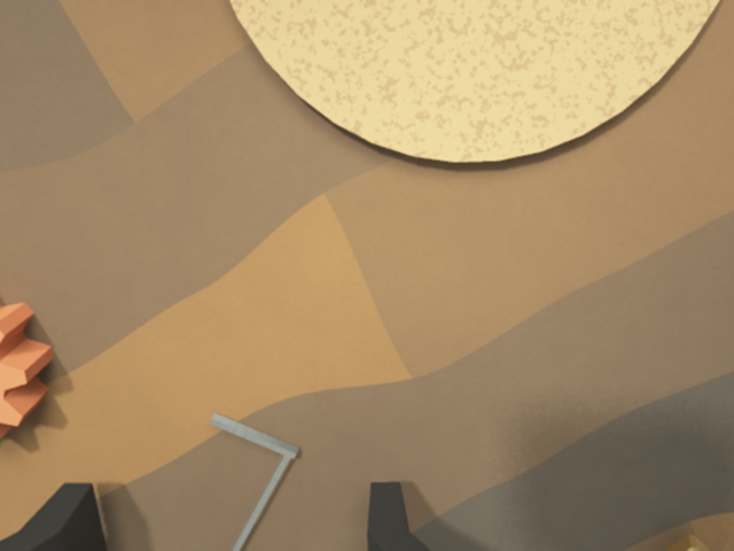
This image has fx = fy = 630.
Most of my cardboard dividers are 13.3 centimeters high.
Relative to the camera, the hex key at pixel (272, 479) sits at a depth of 15.4 centimeters.
